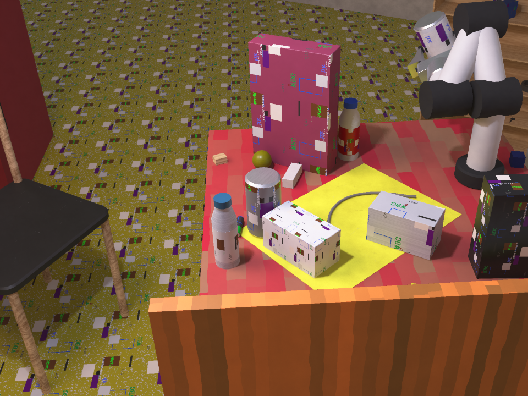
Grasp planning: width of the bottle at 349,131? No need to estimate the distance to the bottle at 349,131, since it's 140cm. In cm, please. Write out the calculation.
Distance from the camera: about 140.0 cm (your figure)
Edges: (338, 129), (359, 129)
Apparent size = 359 - 338 = 21 px
Focal length: about 640 px
Real size = distance from the camera * apparent size / focal length = 140.0 * 21 / 640 = 4.6 cm
